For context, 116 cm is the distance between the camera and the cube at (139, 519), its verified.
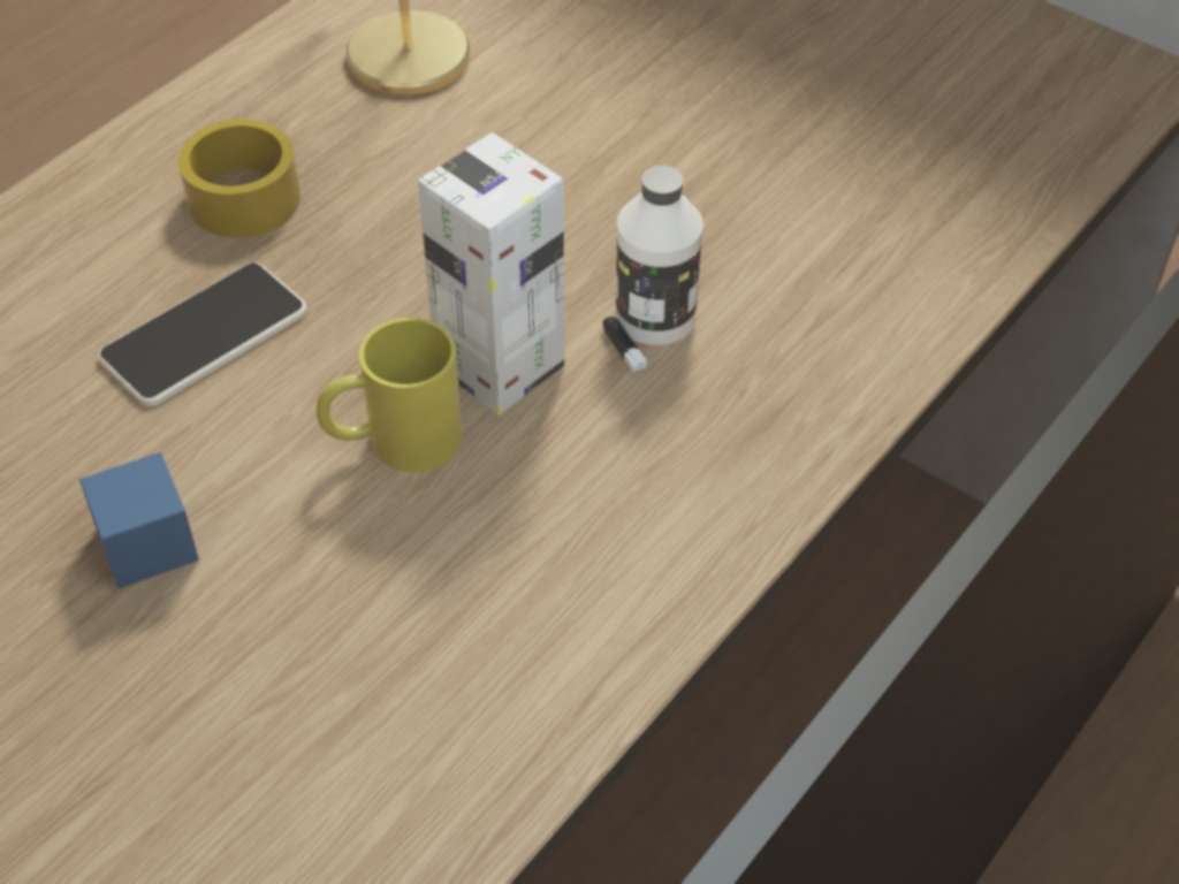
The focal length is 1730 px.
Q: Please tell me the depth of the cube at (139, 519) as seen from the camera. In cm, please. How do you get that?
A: Distance ≈ 116.0 cm (your figure)
So the depth is 116.0 cm.
